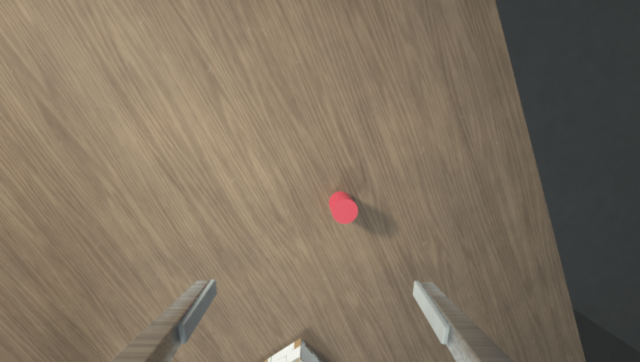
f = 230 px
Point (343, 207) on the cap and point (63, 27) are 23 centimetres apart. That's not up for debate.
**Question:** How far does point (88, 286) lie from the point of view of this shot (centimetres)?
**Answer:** 19.6 centimeters

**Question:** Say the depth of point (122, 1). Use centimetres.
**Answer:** 15.6 centimeters

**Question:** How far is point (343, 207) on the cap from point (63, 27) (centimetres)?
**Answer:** 23 centimeters

